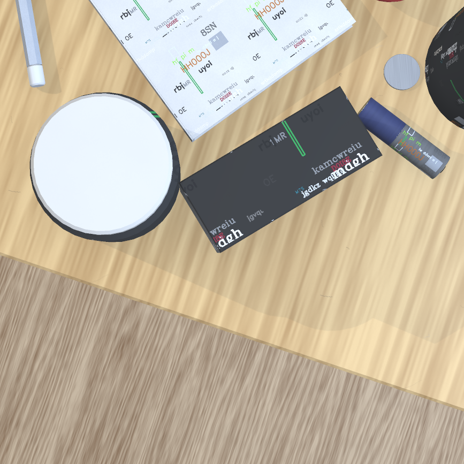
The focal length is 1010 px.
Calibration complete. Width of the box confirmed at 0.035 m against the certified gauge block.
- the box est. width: 0.035 m
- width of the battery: 0.013 m
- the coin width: 0.018 m
